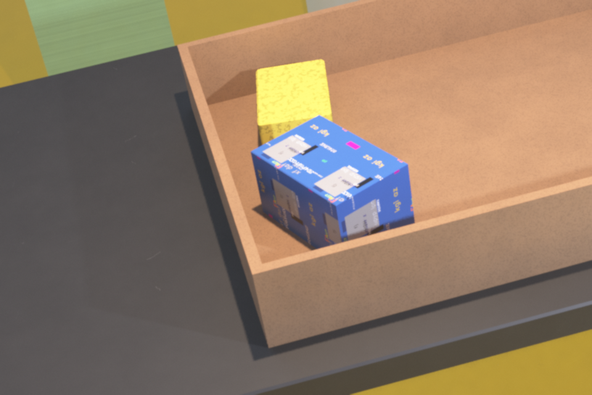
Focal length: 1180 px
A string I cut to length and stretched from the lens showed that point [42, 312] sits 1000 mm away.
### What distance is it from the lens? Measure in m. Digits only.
1

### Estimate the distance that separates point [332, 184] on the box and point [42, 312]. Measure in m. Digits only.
0.269

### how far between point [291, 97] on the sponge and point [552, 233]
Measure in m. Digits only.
0.327

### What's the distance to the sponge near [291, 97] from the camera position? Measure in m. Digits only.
1.144

